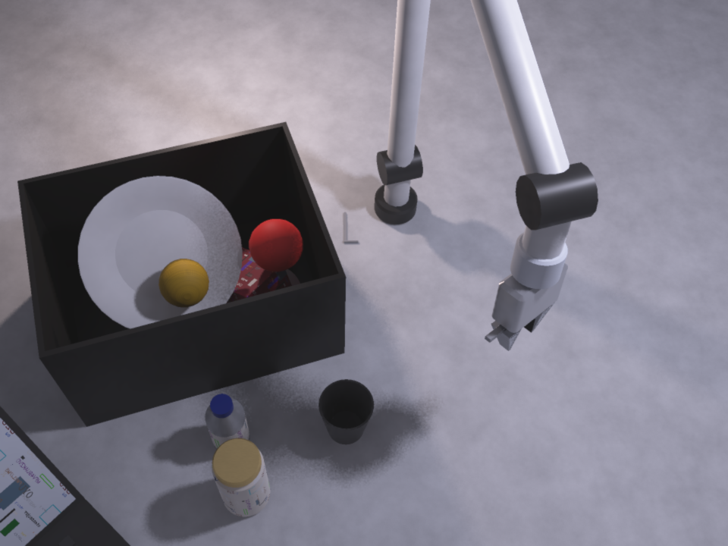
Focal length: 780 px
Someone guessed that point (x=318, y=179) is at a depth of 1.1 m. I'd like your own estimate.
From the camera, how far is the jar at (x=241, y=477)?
0.98 m
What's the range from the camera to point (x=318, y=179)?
1.43 m
